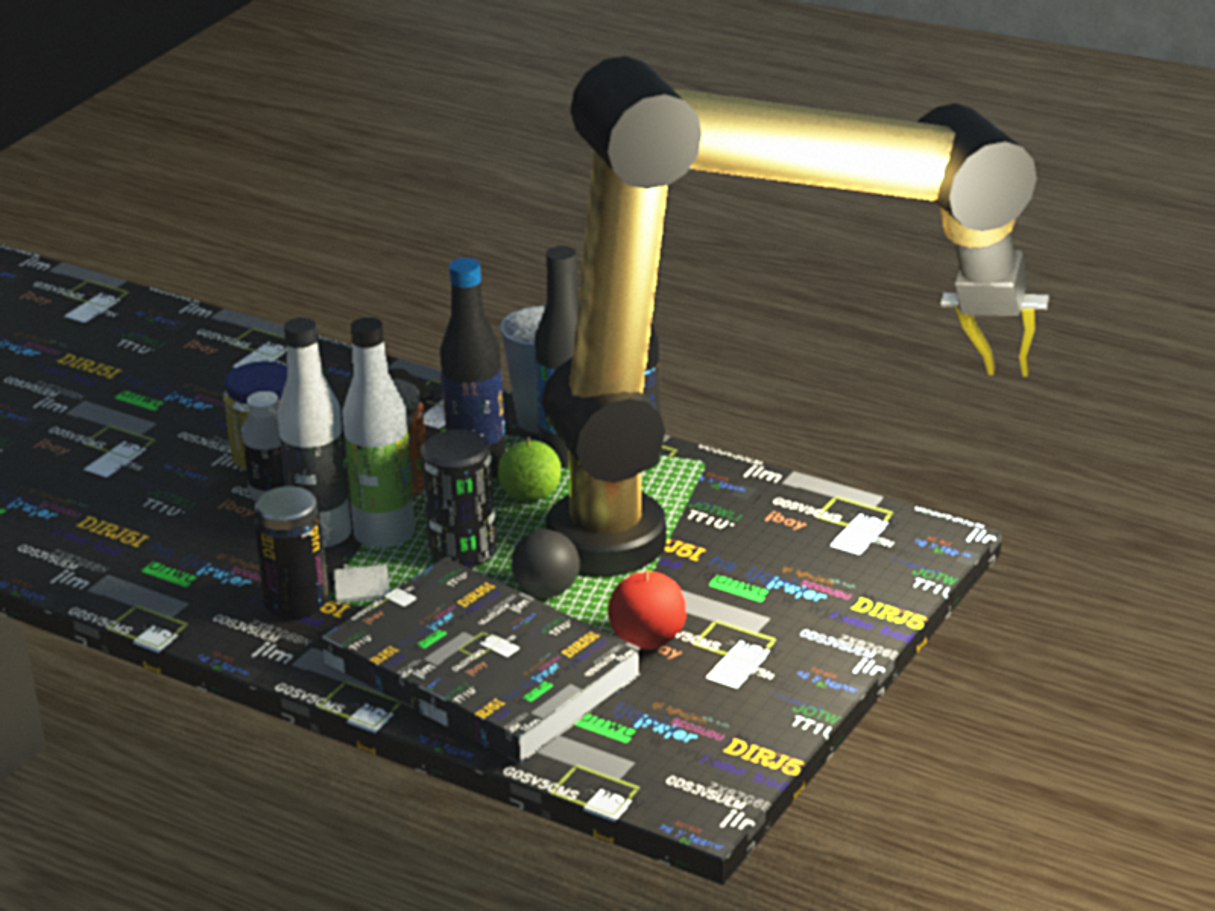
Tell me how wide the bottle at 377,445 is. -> 0.06 meters
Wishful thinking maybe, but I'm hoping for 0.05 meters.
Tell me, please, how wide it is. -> 0.06 meters
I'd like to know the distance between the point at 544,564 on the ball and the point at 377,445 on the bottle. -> 0.2 meters
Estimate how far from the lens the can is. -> 2.38 meters
